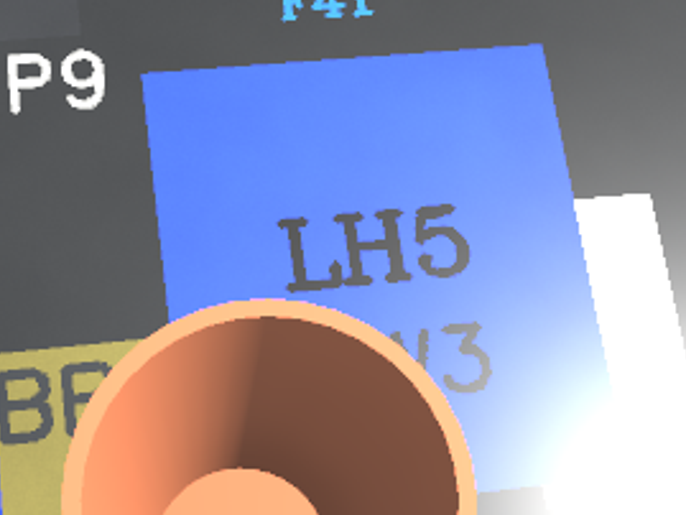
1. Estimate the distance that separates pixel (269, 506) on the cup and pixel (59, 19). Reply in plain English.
Just about 136 millimetres.
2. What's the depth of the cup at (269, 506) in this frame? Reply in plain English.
The cup at (269, 506) sits about 280 millimetres away.
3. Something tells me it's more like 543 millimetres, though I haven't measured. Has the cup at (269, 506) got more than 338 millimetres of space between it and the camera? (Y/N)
N
